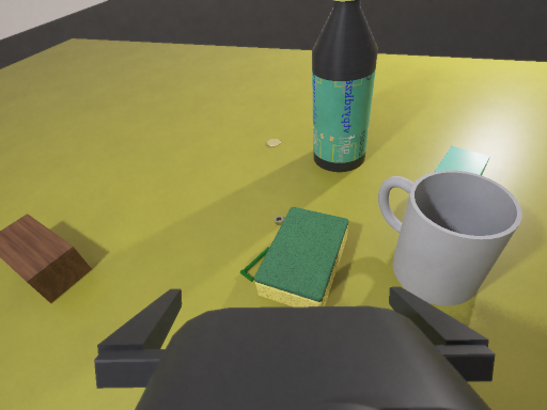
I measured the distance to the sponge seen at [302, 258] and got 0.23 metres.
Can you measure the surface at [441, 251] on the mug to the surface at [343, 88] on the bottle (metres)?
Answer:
0.154
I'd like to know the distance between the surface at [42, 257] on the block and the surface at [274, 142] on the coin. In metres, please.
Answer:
0.248
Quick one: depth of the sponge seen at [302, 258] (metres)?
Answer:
0.23
